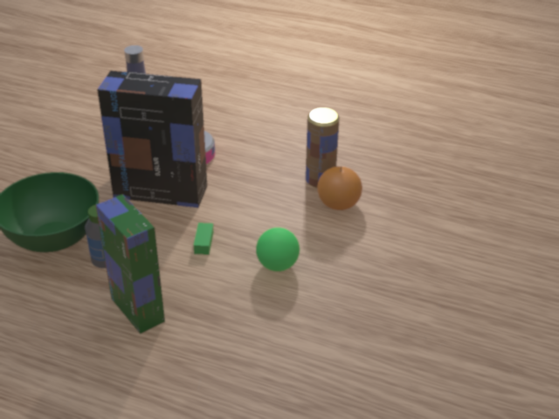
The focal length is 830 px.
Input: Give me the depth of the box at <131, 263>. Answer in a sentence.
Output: It's about 42.3 inches away.
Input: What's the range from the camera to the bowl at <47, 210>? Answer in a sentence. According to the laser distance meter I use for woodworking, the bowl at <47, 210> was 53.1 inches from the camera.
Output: The depth is 53.1 inches.
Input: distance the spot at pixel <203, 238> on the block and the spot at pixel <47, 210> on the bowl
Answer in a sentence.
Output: I get 10.7 inches.
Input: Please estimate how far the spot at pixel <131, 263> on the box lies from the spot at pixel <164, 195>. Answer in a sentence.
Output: I get 12.4 inches.
